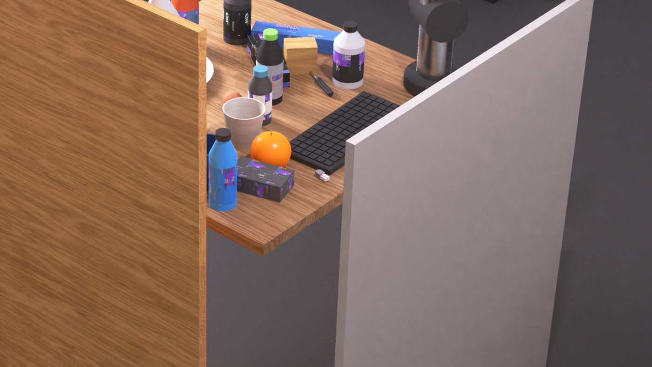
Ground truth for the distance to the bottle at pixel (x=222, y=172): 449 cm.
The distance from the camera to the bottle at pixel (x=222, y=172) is 449 cm.
